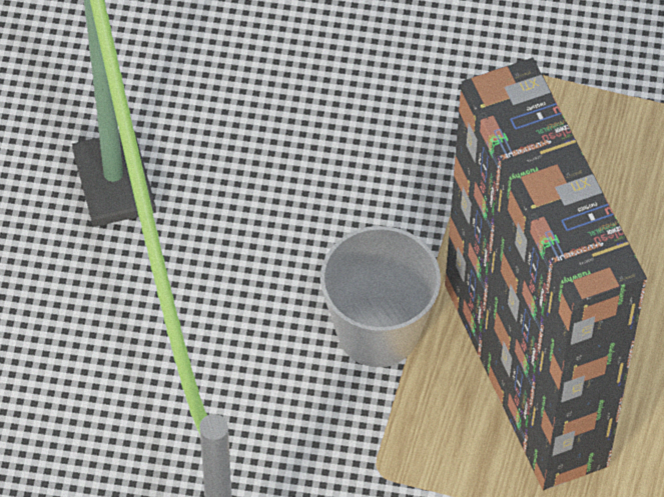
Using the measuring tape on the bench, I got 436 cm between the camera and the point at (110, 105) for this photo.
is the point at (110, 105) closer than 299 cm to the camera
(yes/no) No
